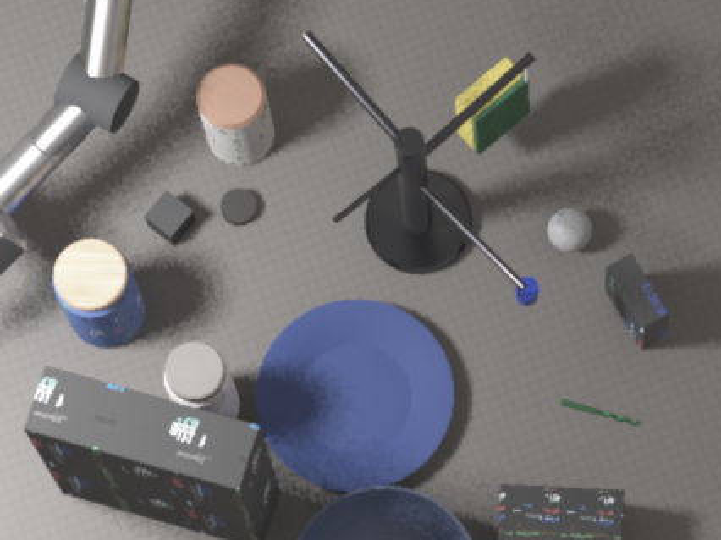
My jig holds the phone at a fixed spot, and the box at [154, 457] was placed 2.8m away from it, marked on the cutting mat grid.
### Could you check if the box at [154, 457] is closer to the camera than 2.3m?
no

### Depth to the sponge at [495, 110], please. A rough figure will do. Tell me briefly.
3m.

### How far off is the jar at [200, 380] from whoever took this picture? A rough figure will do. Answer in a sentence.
The camera is 2.9m from the jar at [200, 380].

